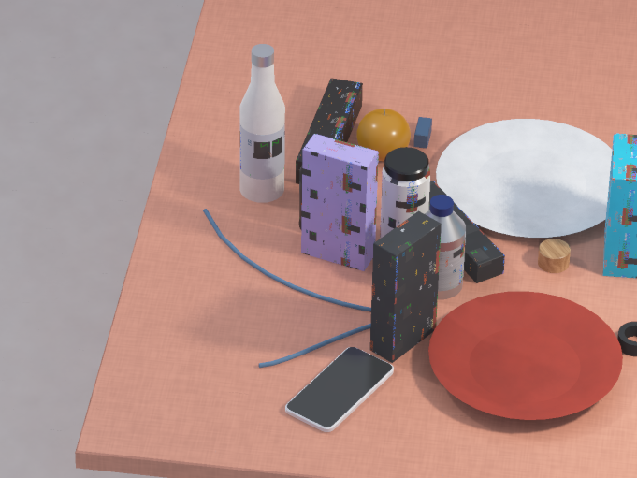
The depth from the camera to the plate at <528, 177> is 443 cm.
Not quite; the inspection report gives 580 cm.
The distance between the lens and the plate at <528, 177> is 580 cm.
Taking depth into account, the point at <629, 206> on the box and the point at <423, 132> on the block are 51 cm apart.
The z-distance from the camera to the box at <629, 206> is 550 cm.
